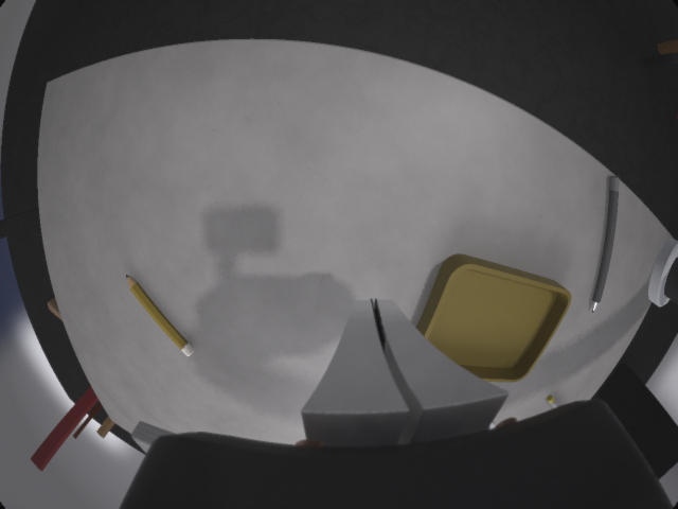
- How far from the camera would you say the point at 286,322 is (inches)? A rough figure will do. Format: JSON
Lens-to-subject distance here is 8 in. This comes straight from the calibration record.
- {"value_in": 8}
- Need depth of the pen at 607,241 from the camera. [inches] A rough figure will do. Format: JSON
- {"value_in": 6}
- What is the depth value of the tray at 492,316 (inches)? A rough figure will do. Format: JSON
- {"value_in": 7}
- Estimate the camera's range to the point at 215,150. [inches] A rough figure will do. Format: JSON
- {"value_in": 6}
